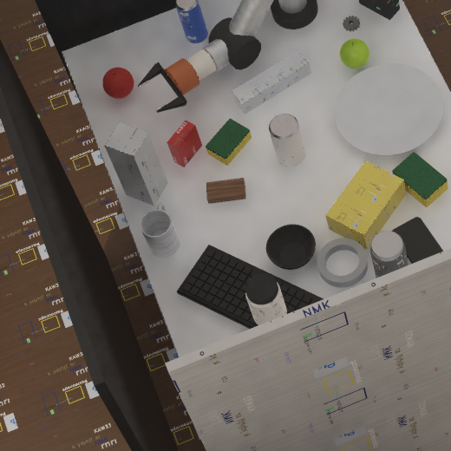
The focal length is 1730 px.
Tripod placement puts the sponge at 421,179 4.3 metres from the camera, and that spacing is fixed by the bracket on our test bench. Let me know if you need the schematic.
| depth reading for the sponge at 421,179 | 4.3 metres |
